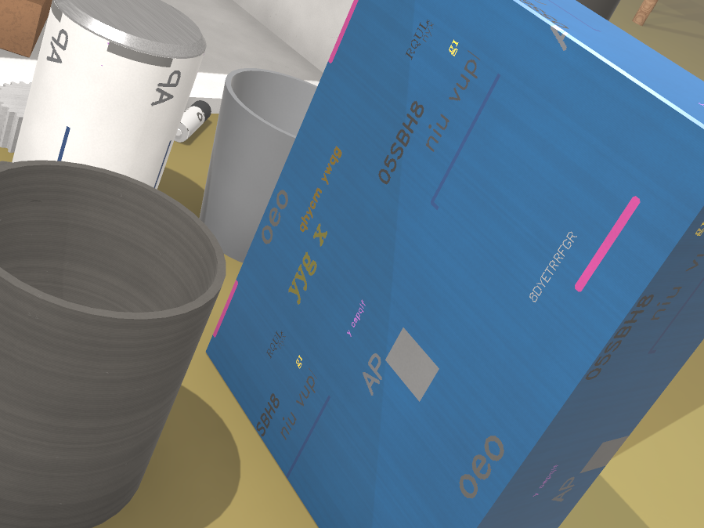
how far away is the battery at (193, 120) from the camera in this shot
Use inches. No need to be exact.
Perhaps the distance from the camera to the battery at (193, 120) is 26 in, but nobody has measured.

About 23 in.

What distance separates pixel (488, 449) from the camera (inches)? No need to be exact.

About 11 in.

